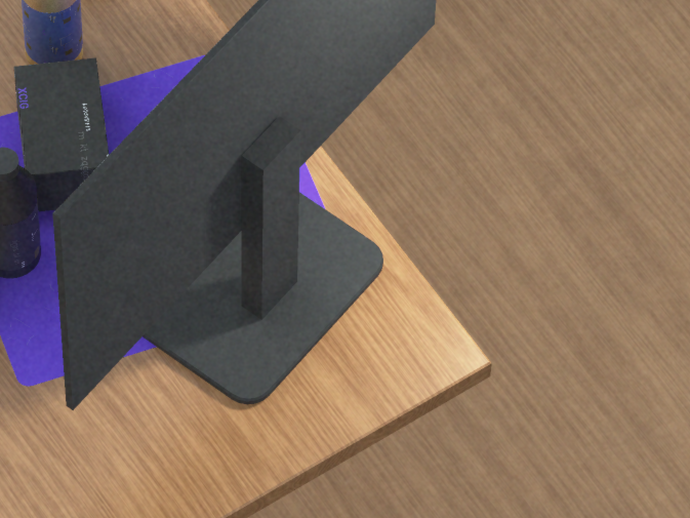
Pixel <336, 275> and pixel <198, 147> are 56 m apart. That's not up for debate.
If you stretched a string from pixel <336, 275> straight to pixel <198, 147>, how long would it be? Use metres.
56 m can't be right. It looks like about 0.39 m.
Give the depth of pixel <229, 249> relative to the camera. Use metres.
Depth: 4.16 m.
